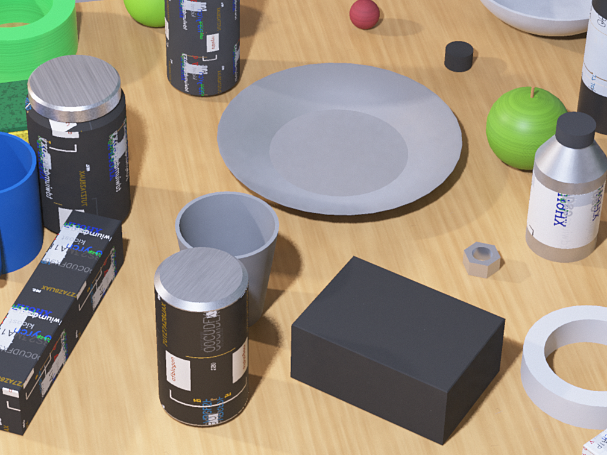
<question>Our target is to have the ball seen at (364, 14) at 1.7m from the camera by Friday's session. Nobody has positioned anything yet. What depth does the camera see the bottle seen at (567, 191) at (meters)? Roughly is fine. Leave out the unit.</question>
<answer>1.5</answer>
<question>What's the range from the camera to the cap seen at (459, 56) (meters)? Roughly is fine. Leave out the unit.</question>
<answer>1.8</answer>
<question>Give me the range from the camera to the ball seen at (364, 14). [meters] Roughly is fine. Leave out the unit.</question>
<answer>1.8</answer>
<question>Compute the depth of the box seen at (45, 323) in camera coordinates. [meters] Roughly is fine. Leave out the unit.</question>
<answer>1.5</answer>
